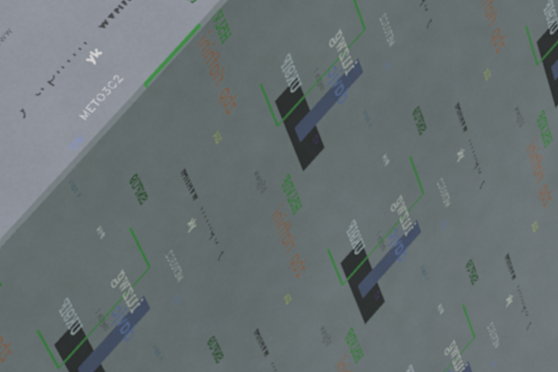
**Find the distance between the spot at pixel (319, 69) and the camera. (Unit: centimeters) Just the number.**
77.1

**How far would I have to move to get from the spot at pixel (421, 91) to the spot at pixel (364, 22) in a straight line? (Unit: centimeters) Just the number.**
3.7

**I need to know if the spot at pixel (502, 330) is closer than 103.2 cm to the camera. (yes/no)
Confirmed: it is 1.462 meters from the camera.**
No

